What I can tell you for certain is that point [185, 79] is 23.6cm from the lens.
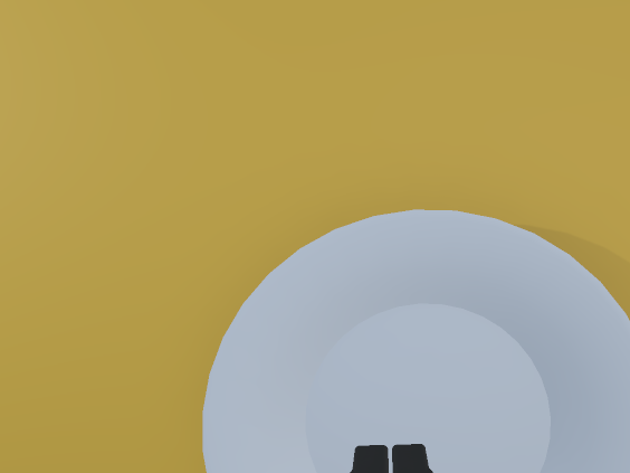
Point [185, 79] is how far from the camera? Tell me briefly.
Based on your figure, 23.6cm.
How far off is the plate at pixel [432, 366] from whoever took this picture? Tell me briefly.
The camera is 22.7cm from the plate at pixel [432, 366].
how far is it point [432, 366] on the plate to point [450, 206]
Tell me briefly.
6.5cm
